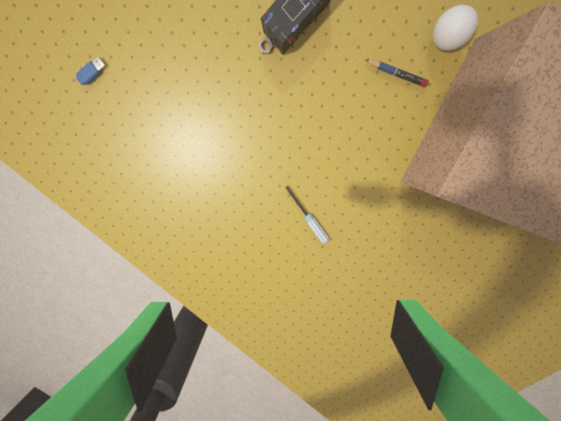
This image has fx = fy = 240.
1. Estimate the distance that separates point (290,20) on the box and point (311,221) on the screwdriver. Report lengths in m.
0.258m.
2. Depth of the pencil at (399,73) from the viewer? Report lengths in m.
0.322m.
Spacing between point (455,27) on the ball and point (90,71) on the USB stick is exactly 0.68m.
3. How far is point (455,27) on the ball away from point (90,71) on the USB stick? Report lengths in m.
0.68m.
